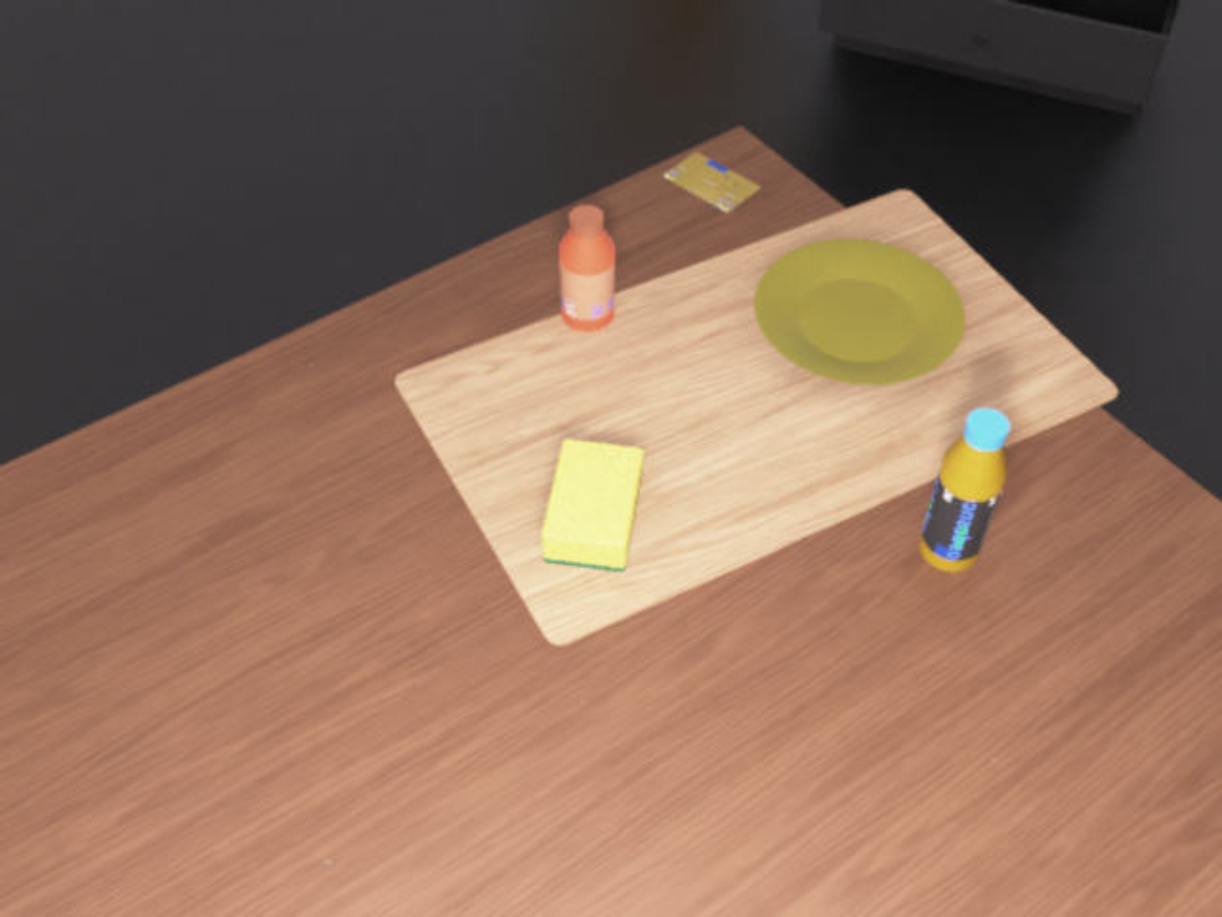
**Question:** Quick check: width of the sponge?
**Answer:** About 0.068 metres.

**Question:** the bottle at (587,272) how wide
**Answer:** 0.047 metres

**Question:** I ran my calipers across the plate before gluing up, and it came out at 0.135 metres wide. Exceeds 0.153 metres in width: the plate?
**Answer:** no

